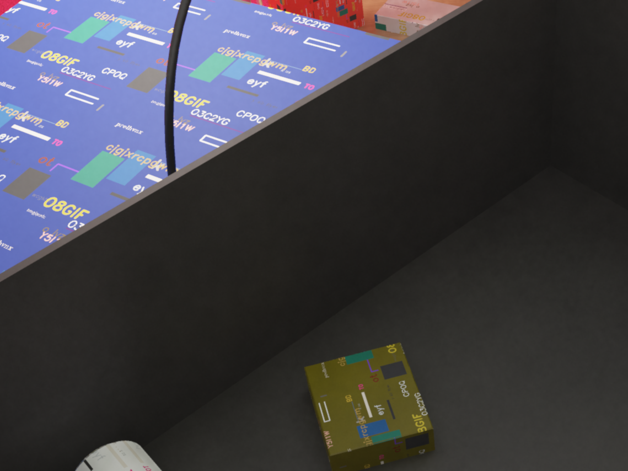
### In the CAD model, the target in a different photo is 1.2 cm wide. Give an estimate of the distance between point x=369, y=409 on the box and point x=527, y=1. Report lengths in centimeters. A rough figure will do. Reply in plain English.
Roughly 35 cm in a straight line.

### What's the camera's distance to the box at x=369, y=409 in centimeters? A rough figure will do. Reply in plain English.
Looks like 78 cm.

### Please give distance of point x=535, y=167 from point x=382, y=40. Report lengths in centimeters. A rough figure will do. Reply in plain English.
Around 29 cm, point to point.

